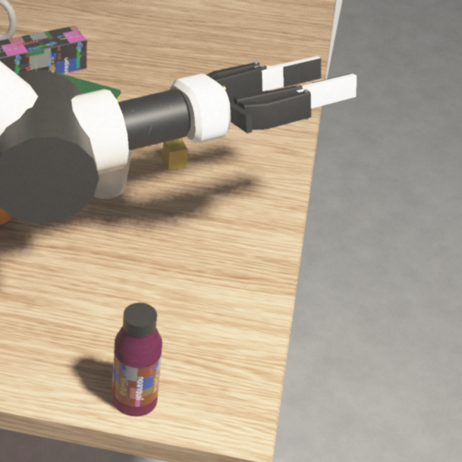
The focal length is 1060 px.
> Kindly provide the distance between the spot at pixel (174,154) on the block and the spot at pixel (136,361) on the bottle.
I get 15.2 in.
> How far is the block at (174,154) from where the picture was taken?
Around 49.2 in.
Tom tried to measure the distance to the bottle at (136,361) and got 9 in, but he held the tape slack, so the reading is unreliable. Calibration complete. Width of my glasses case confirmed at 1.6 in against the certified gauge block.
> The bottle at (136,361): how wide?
The bottle at (136,361): about 1.6 in.
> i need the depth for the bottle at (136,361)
Approximately 37 in.
